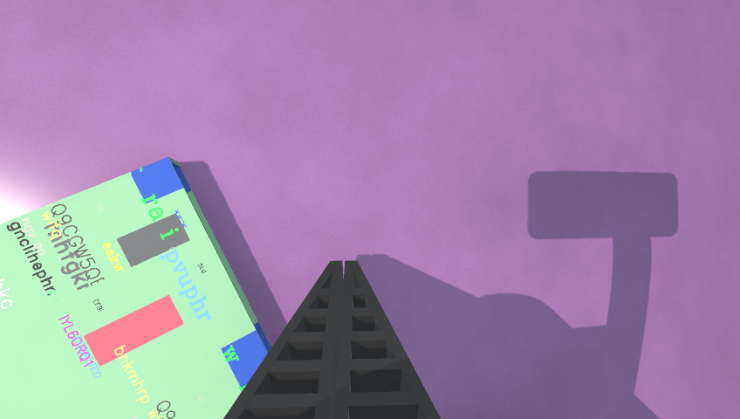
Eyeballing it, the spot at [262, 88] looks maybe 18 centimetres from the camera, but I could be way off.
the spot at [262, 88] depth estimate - 14 centimetres.
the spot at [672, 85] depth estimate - 18 centimetres.
